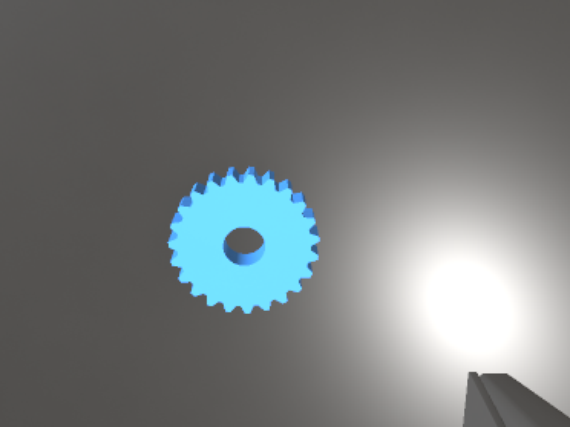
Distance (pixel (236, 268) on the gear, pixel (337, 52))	7 cm.
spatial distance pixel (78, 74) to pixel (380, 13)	8 cm.
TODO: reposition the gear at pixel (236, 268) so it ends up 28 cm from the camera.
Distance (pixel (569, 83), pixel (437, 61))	4 cm.
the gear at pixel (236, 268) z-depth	18 cm.
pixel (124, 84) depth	17 cm.
